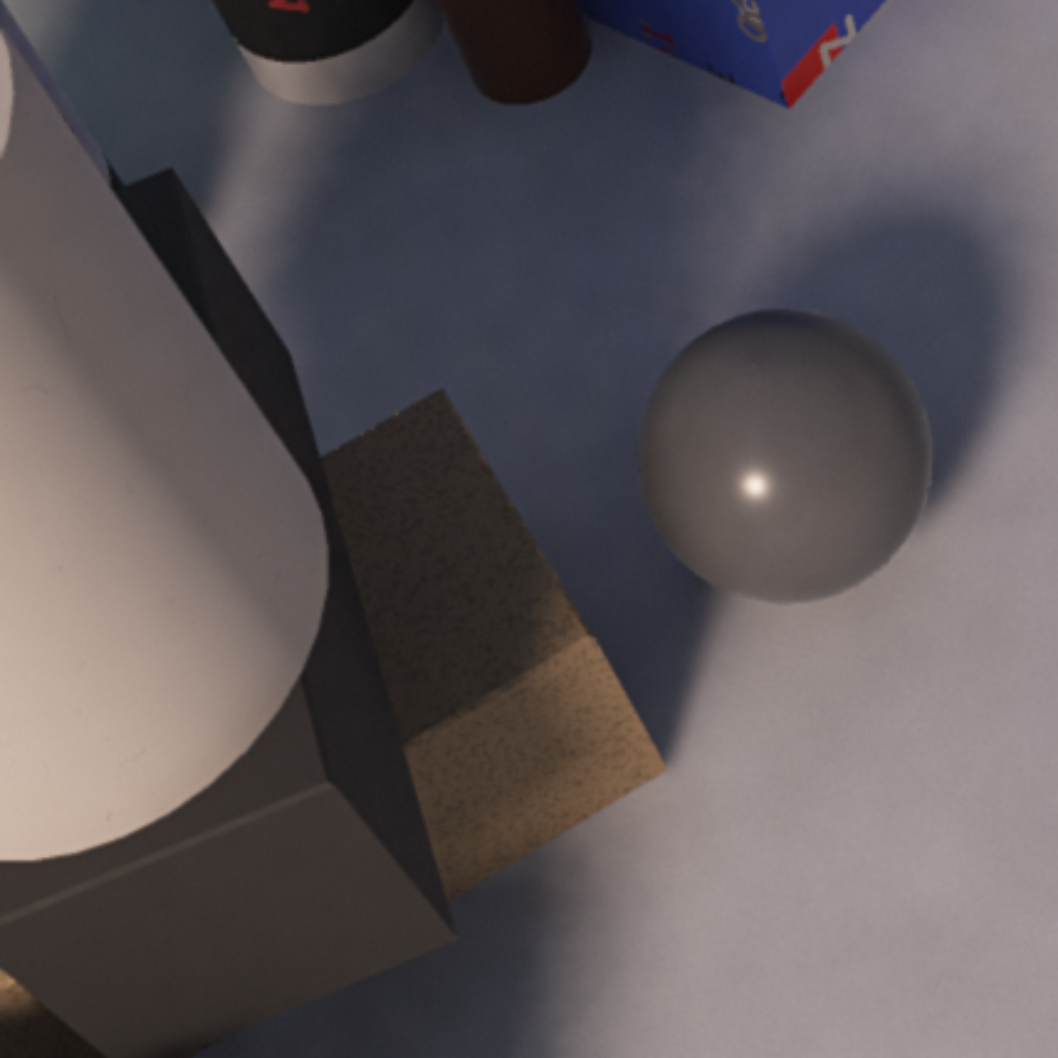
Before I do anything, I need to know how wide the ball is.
~55mm

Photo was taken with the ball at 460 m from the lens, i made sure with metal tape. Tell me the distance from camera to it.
About 456mm, going by the photo. Is 460 m a typo?

